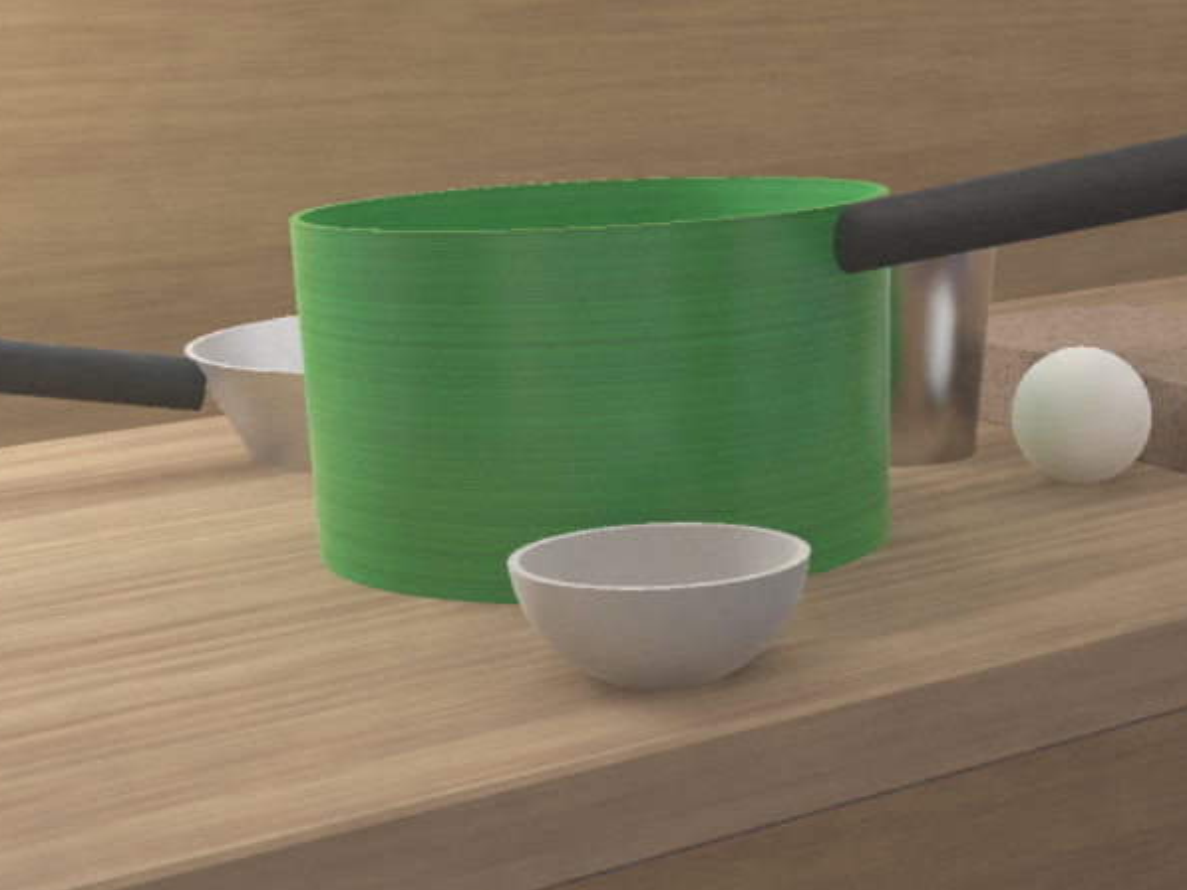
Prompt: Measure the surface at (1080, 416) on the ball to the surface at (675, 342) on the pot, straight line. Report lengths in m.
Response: Roughly 0.2 meters.

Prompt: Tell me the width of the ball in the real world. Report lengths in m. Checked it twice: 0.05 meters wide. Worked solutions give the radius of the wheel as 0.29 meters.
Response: 0.05 meters.

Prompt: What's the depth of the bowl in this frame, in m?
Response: Roughly 0.68 meters.

